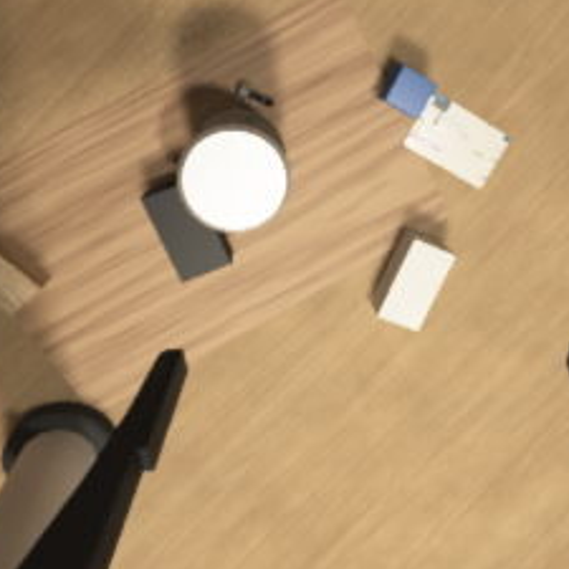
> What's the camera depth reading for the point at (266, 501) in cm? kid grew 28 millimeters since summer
In camera coordinates, the point at (266, 501) has a depth of 62.9 cm.
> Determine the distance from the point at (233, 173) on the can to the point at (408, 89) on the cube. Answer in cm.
Between the point at (233, 173) on the can and the point at (408, 89) on the cube, the distance is 16.4 cm.
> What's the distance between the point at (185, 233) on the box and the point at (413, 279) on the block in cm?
Measured in 3D, the distance from the point at (185, 233) on the box to the point at (413, 279) on the block is 19.5 cm.
